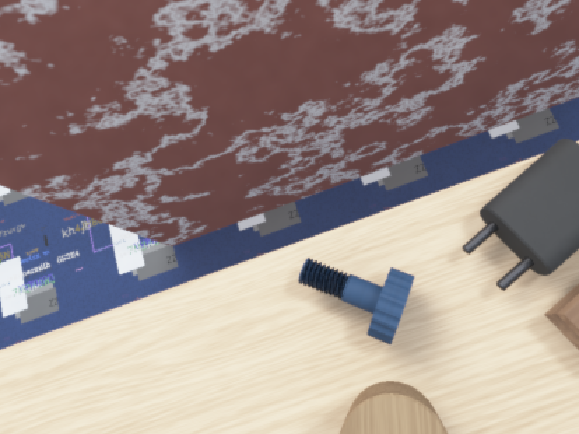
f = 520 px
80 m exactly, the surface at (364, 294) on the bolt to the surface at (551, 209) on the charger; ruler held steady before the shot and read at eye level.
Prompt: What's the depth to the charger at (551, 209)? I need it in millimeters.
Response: 200 mm.

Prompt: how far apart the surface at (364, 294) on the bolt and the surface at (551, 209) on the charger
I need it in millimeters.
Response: It looks closer to 80 mm, so I'd double-check that 80 m.

